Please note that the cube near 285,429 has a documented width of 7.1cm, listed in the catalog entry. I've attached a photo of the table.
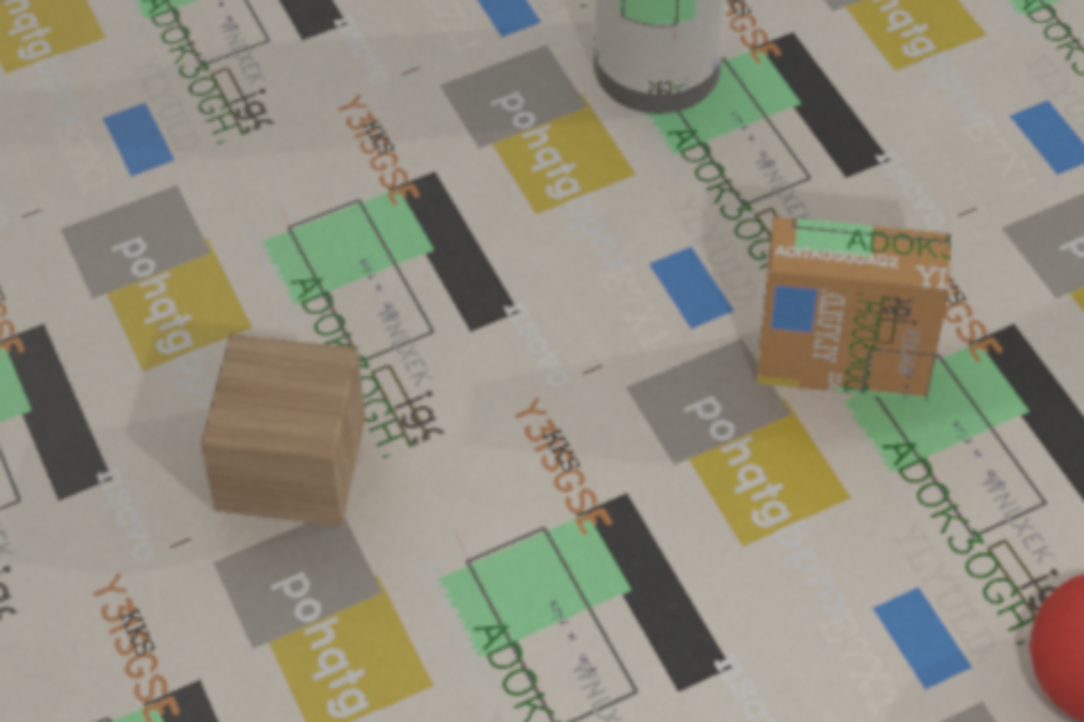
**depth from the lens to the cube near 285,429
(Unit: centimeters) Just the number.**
110.6

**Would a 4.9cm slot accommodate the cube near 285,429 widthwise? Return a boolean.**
False

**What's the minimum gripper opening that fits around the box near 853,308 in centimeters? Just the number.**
8.2

